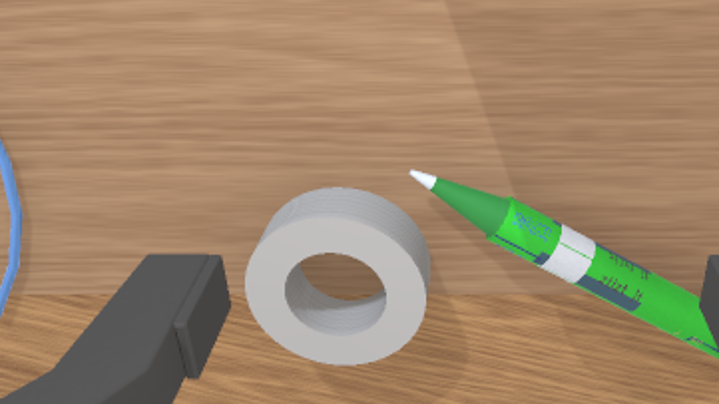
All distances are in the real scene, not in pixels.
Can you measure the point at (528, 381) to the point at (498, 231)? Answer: 3 inches.
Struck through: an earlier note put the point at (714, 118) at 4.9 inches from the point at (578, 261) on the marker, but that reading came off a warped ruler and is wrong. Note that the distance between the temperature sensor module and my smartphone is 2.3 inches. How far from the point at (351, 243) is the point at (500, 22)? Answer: 3.1 inches.
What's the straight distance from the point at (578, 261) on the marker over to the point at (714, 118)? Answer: 2.3 inches.
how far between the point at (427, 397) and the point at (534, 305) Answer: 2.3 inches.
